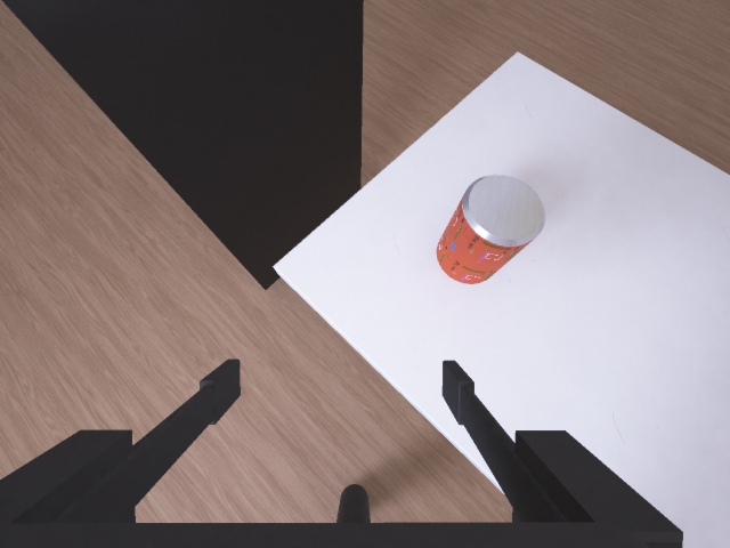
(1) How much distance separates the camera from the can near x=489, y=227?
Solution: 27 cm
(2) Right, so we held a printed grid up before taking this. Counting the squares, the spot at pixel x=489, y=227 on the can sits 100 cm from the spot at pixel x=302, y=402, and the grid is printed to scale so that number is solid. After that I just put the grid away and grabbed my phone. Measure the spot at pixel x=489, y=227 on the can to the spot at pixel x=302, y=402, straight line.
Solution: 100 cm
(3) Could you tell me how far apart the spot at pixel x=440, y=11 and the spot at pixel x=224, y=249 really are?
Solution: 183.3 cm
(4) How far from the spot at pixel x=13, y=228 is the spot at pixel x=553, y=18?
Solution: 290.2 cm
